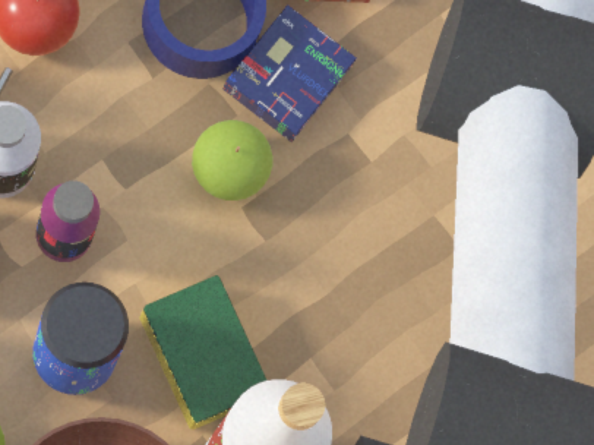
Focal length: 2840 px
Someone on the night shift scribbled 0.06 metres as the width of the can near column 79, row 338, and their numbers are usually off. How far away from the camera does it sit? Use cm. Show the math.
Actual size ≈ 6.4 cm
Edges: (40, 320), (119, 355)
Size in the image = √((119 - 40)² + (355 - 320)²) = 86 px
Depth = focal length · actual size / size in the image = 2840 · 6.4 / 86 = 211.3 cm
